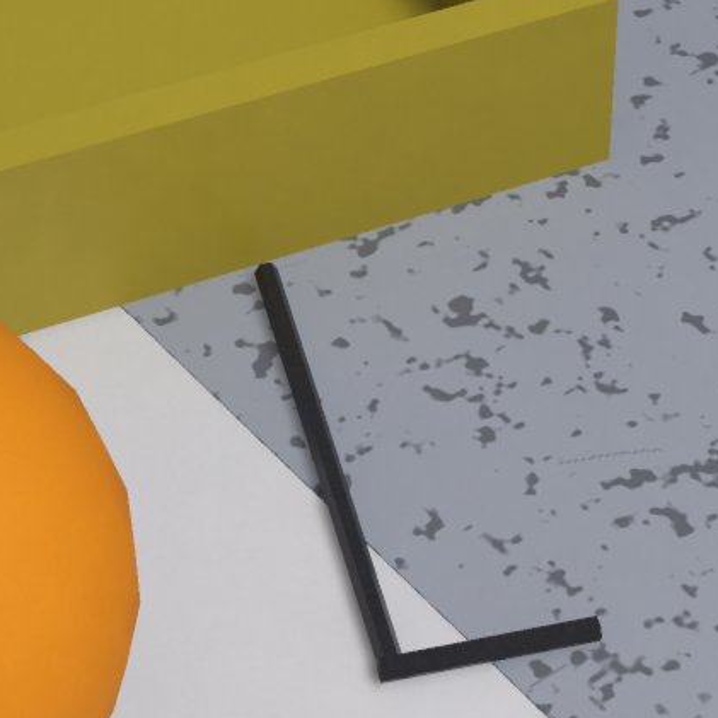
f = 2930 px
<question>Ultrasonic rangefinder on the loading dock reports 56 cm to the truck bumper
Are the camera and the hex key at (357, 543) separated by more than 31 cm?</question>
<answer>yep</answer>
